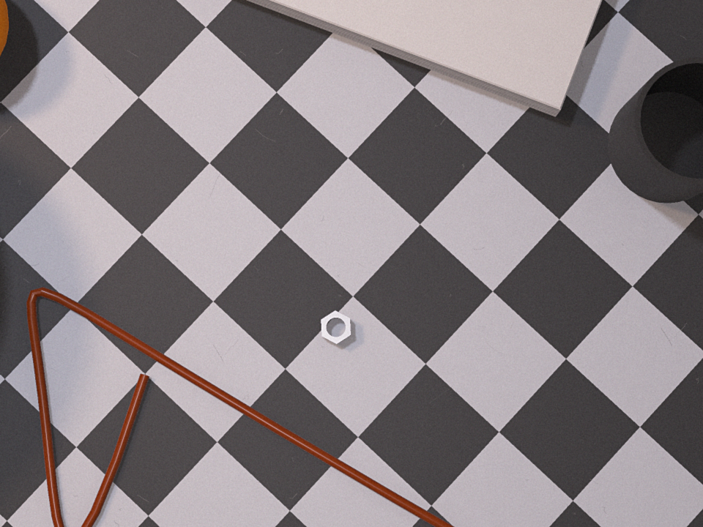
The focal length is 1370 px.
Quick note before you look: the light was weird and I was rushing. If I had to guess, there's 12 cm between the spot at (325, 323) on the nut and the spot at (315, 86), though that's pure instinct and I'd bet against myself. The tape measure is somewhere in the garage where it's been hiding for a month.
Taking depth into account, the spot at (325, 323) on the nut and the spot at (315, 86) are 13.5 cm apart.
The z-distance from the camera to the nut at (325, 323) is 75.8 cm.
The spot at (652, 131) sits 77.1 cm from the camera.
